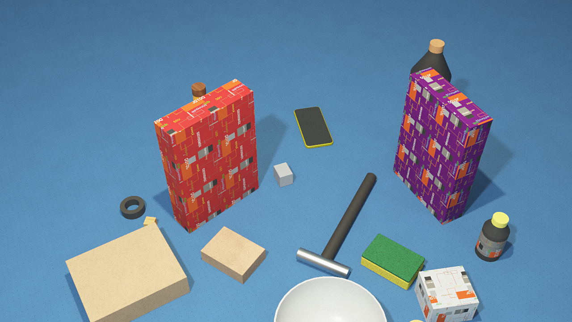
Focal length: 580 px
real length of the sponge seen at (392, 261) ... 111mm.
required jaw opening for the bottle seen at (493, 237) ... 50mm.
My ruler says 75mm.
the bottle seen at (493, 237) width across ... 75mm.
